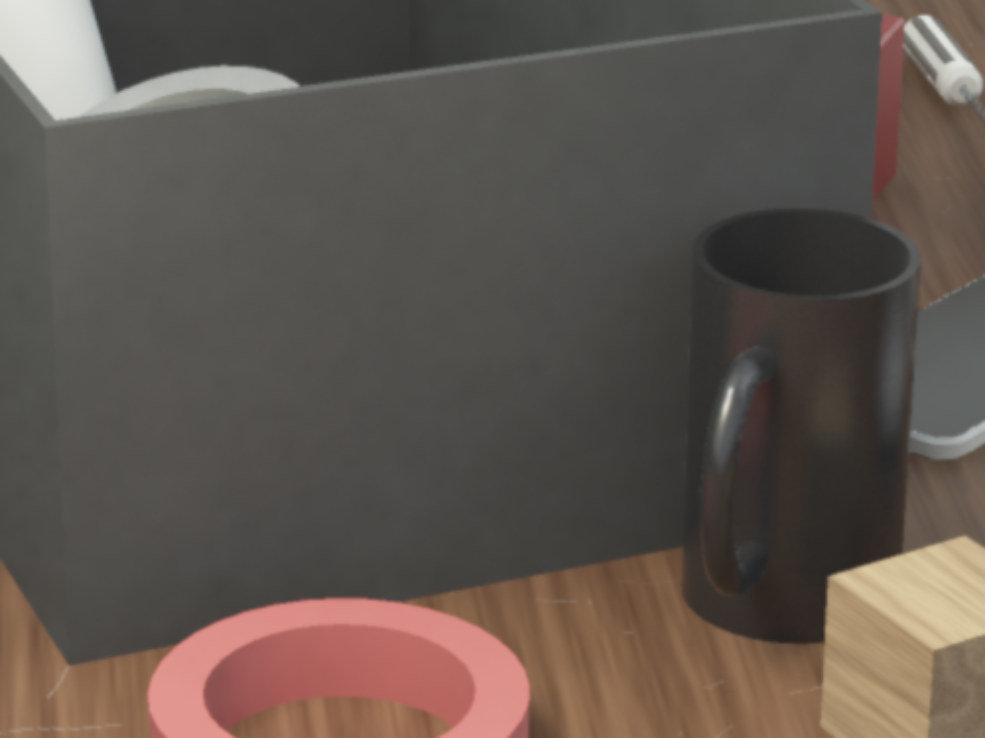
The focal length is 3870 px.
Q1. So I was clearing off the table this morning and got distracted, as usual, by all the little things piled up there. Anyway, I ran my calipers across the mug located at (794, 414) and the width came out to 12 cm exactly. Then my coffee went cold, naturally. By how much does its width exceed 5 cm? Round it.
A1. Going by the figure you gave, it's 7 cm.

